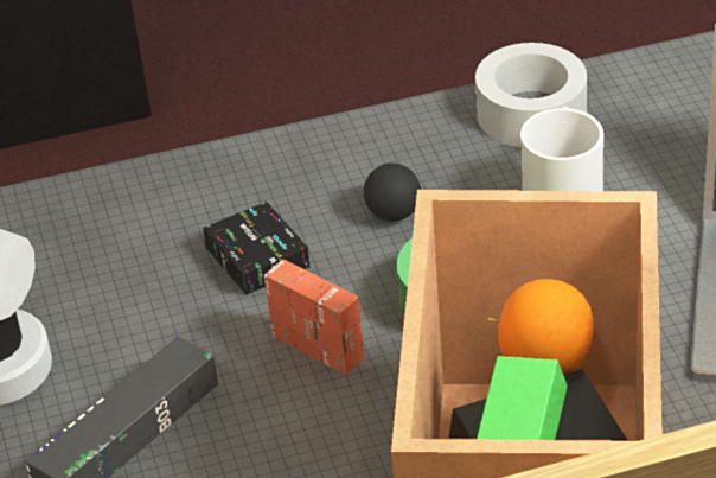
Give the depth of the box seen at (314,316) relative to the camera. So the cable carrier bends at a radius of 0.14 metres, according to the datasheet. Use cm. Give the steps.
True size ≈ 9.8 cm
Edge pixels: (266, 293), (362, 340)
Size in pixels = √((362 - 266)² + (340 - 293)²) = 107 px
Focal length ≈ 2140 px
Distance from the camera = focal length · true size / size in pixels = 2140 · 9.8 / 107 = 196.0 cm
